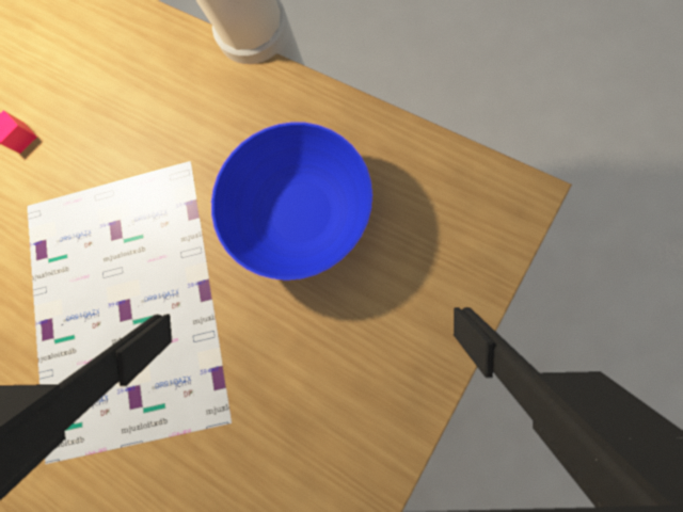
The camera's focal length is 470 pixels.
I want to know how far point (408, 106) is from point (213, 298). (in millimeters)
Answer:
1072 millimeters.
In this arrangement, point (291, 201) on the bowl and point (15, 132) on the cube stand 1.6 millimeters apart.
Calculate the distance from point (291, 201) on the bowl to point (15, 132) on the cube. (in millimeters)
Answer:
That 1.6 millimeters doesn't fit this picture. I'd estimate 349 millimeters.
